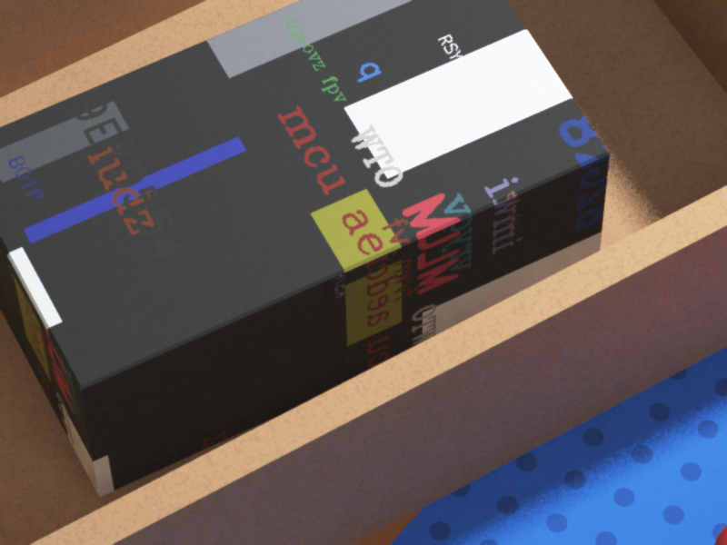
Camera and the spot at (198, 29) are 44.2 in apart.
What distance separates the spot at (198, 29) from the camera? Depth: 44.2 in.
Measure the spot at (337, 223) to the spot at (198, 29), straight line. Straight line: 6.3 in.
